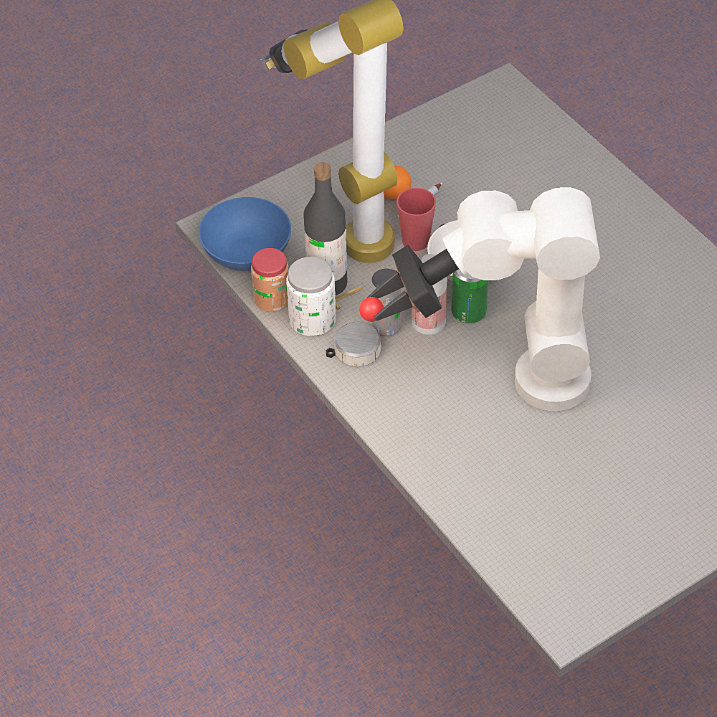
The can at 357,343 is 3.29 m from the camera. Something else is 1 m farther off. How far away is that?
4.29 m.
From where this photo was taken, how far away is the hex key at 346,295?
3.41 m.
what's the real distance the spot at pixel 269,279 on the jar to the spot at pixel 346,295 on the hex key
0.17 m.
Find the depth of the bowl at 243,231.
3.52 m.
